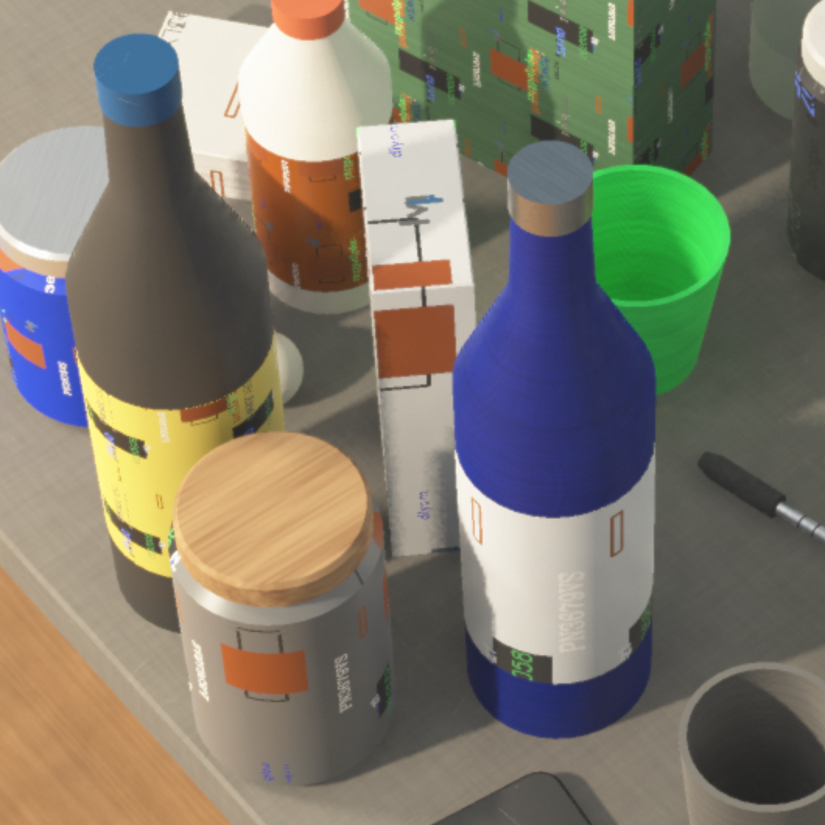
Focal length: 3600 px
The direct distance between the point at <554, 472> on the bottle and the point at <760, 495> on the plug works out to 0.22 m.
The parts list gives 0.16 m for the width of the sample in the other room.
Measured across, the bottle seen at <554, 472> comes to 0.07 m.
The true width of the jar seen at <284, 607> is 0.08 m.
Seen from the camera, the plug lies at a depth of 1.53 m.
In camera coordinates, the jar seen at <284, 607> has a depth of 1.35 m.
